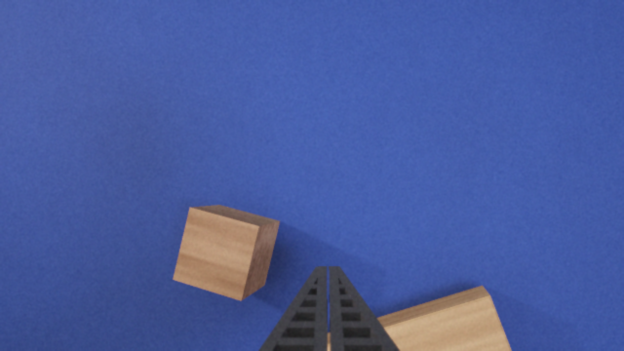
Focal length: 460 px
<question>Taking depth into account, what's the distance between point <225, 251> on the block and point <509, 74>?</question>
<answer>147 mm.</answer>
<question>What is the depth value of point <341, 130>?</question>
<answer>219 mm.</answer>
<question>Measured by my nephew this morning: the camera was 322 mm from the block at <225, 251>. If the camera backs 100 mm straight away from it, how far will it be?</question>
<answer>422 mm.</answer>
